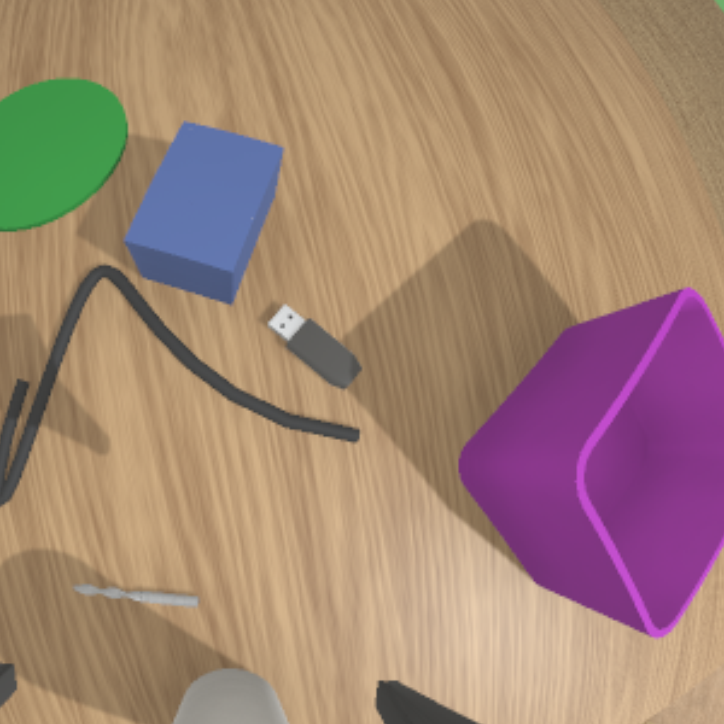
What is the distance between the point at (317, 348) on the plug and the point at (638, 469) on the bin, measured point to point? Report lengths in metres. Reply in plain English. The straight-line distance between the point at (317, 348) on the plug and the point at (638, 469) on the bin is 0.207 metres.
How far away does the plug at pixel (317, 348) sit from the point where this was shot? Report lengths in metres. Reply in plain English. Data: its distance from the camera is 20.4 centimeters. The camera is separated from the plug at pixel (317, 348) by 0.204 metres.
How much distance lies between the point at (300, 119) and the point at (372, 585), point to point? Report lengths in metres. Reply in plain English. As the crow flies, the point at (300, 119) to the point at (372, 585) is 0.238 metres.
